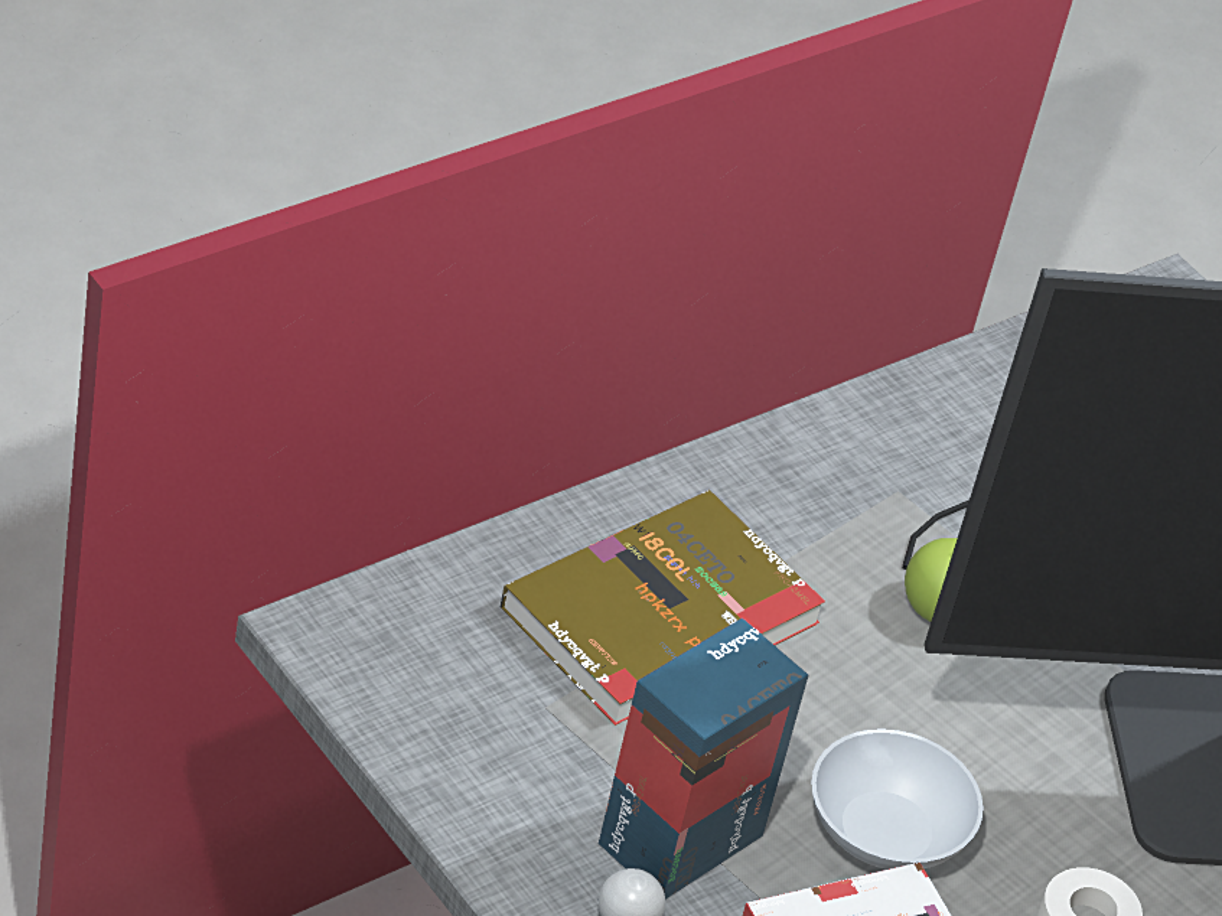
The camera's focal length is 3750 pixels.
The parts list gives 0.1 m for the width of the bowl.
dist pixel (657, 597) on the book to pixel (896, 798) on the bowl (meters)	0.2
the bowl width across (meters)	0.1
